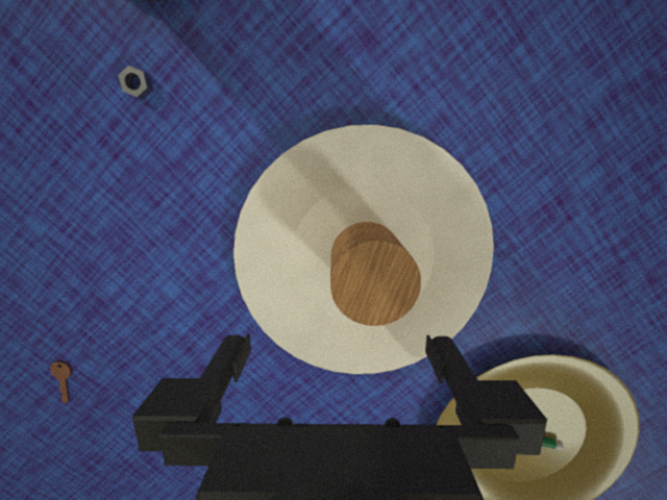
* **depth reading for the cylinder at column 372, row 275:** 225 millimetres
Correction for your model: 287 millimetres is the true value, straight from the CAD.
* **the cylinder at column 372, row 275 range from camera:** 287 millimetres
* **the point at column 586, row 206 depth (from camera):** 367 millimetres
